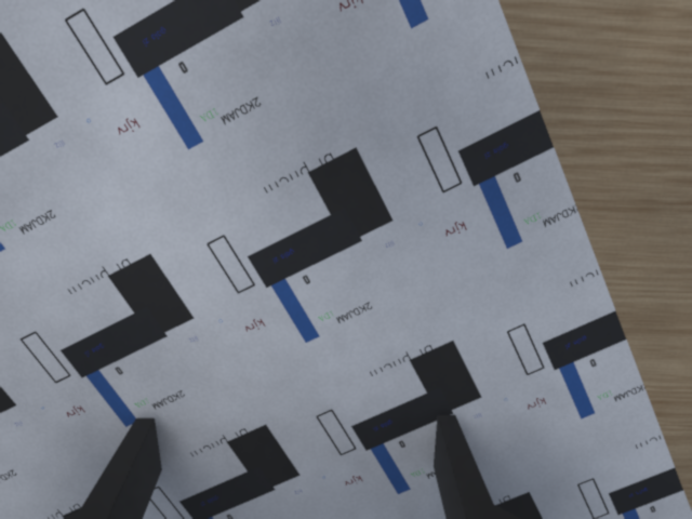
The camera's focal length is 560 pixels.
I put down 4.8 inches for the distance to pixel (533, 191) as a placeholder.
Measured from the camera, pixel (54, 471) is 6.4 inches away.
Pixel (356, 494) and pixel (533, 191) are 4 inches apart.
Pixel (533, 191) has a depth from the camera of 5.4 inches.
